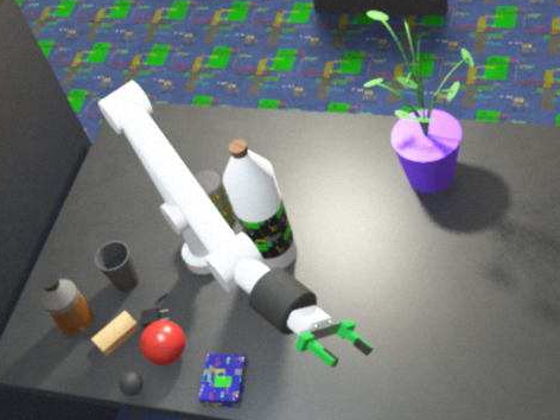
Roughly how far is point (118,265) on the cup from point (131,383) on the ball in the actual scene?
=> roughly 0.27 metres
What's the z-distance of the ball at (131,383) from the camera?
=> roughly 1.7 metres
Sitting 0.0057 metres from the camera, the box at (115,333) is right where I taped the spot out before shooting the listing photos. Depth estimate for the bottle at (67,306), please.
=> roughly 1.76 metres
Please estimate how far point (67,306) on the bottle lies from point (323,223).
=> roughly 0.51 metres
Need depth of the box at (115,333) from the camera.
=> 0.0057 metres can't be right. It looks like about 1.8 metres.
